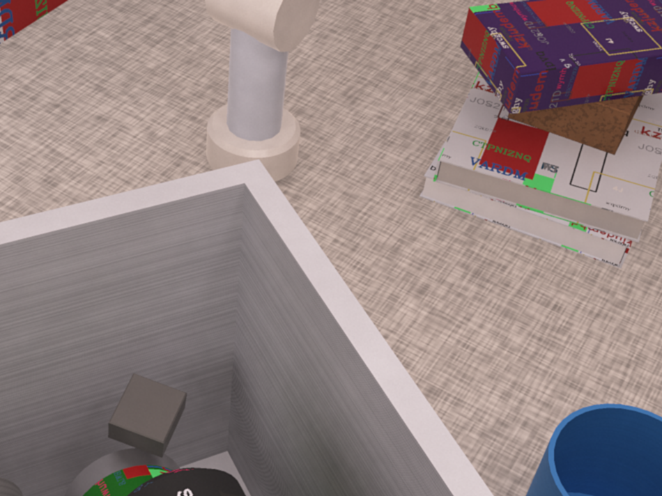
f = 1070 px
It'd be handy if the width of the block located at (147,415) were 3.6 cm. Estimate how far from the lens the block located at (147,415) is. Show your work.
Actual size: about 3.1 cm
Edge pixels: (118, 404), (176, 426)
Size in the image = sqrt((176 - 118)^2 + (426 - 404)^2) = 62 px
Distance = focal length * actual size / size in the image = 1070 * 3.1 / 62 = 53.5 cm
